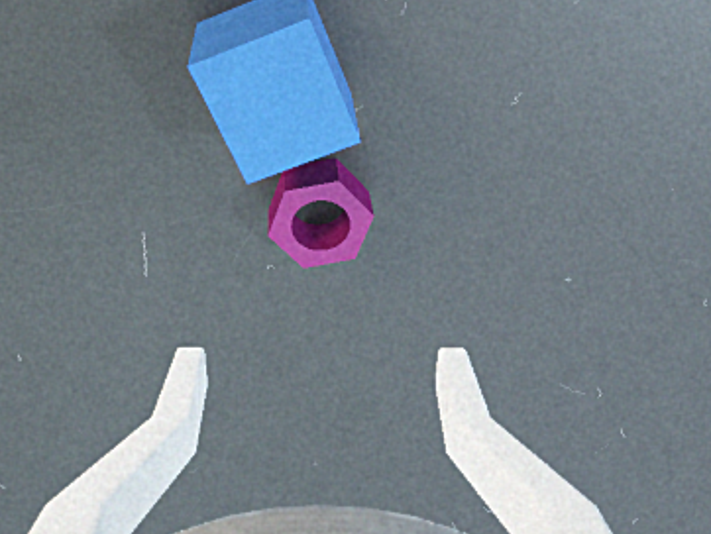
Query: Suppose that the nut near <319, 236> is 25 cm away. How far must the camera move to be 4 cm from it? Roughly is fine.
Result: 21 cm.
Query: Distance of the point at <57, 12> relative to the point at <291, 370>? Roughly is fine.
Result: 13 cm.
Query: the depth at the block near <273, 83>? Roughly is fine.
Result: 20 cm.
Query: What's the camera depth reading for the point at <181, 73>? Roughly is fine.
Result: 22 cm.
